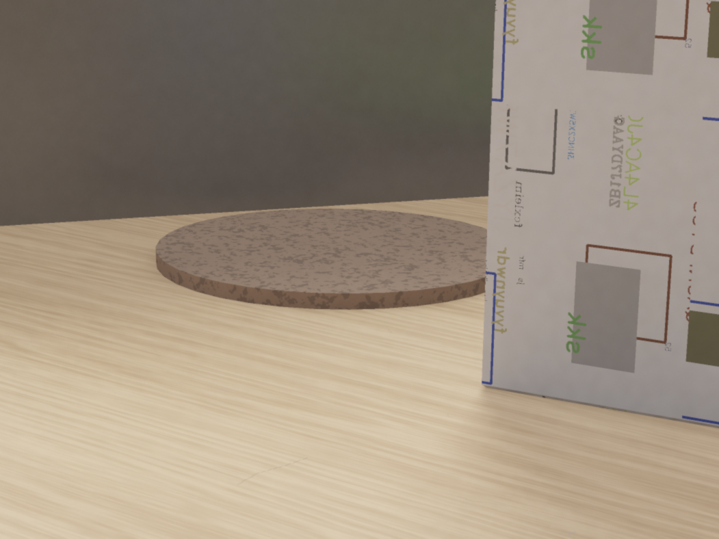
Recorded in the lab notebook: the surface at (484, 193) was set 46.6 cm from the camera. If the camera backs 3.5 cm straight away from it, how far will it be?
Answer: 50.1 cm
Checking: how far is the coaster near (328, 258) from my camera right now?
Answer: about 37.5 cm
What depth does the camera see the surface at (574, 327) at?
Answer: about 28.4 cm
